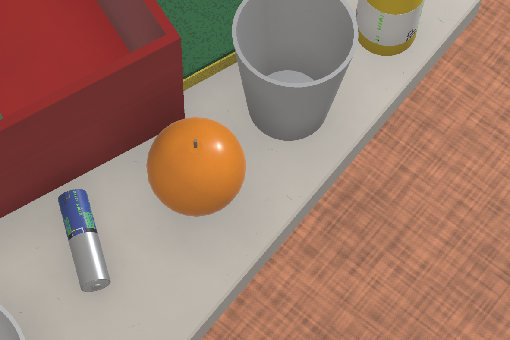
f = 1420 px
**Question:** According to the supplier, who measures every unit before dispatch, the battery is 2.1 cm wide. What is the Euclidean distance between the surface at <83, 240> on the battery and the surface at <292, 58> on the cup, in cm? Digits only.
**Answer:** 21.1

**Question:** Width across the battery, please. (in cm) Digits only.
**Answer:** 2.1

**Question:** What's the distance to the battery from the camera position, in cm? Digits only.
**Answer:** 100.5

